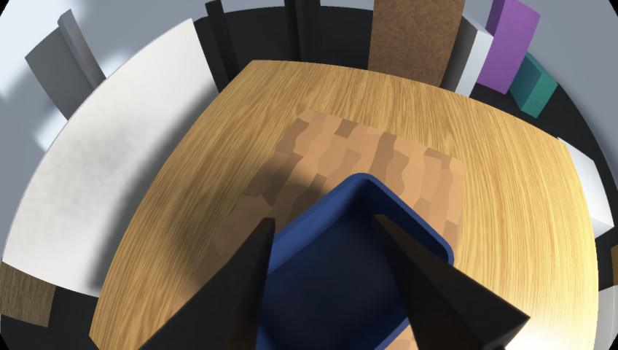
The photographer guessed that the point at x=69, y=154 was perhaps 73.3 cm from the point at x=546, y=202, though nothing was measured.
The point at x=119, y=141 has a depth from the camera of 35.3 cm.
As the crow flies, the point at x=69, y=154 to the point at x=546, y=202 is 91.9 cm.
